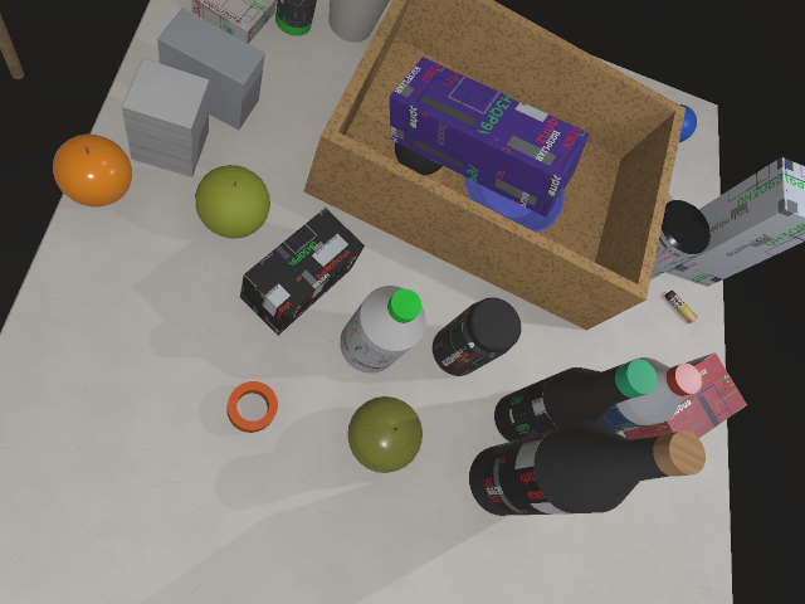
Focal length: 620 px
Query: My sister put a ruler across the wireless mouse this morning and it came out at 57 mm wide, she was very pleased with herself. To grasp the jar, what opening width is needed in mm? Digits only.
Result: 58
